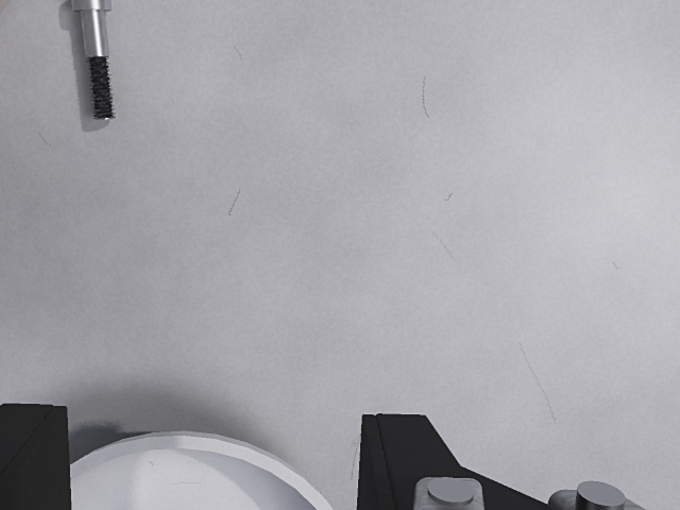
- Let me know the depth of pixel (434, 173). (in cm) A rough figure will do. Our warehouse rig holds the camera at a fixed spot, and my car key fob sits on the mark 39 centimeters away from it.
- 16 centimeters
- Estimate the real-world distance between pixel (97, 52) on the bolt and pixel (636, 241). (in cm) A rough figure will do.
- 13 centimeters
